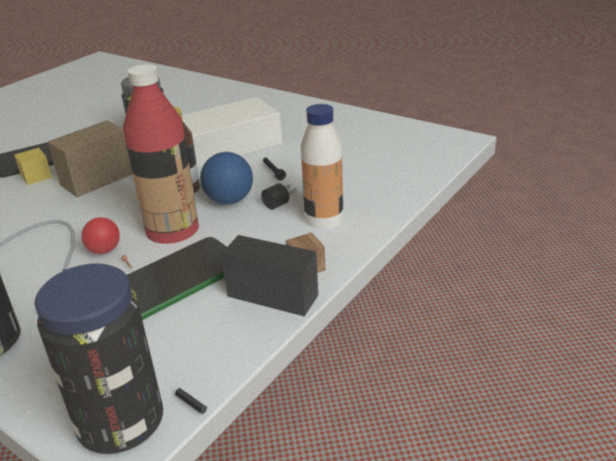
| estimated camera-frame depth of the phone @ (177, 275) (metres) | 0.689 |
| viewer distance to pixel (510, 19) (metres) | 3.81 |
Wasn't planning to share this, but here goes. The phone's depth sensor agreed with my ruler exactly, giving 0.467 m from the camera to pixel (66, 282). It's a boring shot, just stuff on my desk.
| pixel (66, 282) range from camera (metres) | 0.467 |
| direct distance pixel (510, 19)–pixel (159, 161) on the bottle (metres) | 3.59 |
